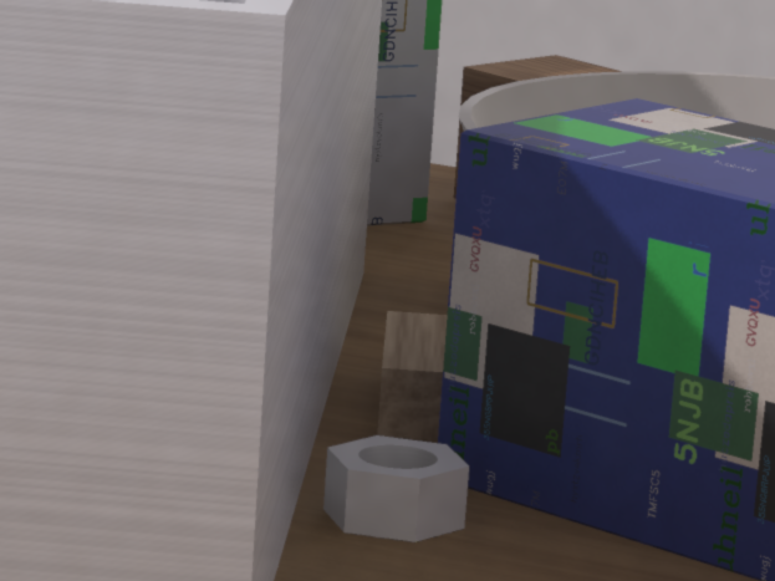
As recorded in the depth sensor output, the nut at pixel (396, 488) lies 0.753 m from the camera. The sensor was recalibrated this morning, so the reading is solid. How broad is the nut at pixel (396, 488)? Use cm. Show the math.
Distance from the camera ~ 75.3 cm, as given
Endpoints: (324, 483), (466, 494)
Apparent size = sqrt((466 - 324)**2 + (494 - 483)**2) = 142 px
Focal length ~ 3710 px
True size = distance from the camera * apparent size / focal length = 75.3 * 142 / 3710 = 2.9 cm
